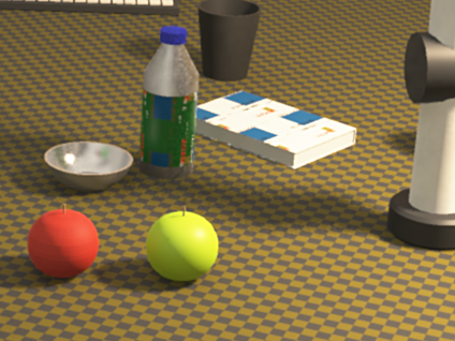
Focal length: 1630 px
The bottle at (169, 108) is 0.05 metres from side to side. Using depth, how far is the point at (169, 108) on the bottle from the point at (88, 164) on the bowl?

0.09 metres

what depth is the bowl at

Depth: 1.52 metres.

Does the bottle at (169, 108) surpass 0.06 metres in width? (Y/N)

N

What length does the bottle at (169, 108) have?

0.14 metres.

